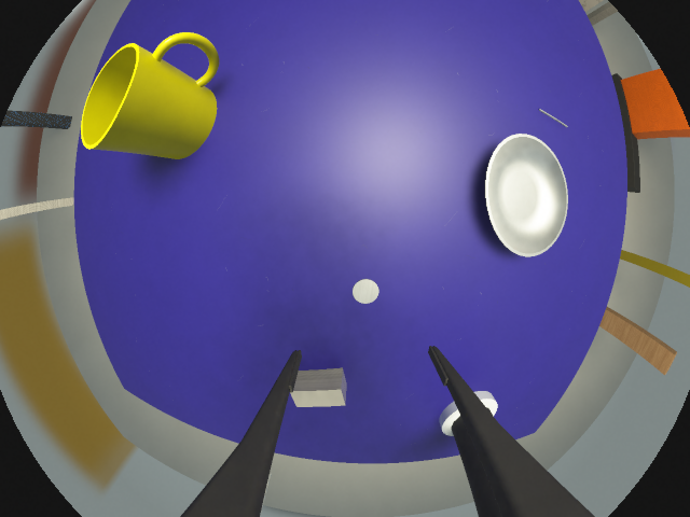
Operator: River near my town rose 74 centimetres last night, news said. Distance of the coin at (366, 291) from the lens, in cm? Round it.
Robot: 21 centimetres
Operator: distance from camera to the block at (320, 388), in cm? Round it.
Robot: 21 centimetres
